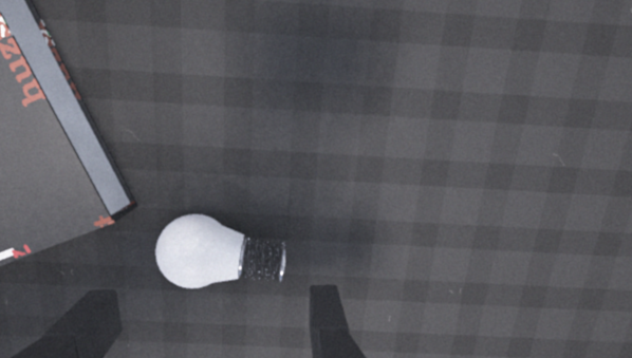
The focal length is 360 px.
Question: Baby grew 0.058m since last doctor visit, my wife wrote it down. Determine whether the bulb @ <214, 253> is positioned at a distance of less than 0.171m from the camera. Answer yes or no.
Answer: Yes.

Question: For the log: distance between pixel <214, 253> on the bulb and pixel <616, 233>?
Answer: About 0.17m.

